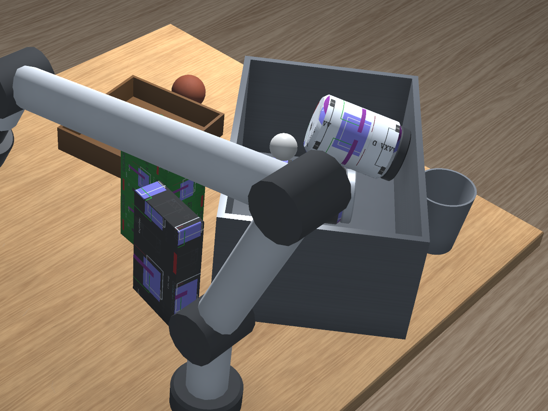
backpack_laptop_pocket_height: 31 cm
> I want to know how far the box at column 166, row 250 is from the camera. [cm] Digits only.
128
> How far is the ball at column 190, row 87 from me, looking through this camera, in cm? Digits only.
169.9
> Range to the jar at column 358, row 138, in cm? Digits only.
145.7
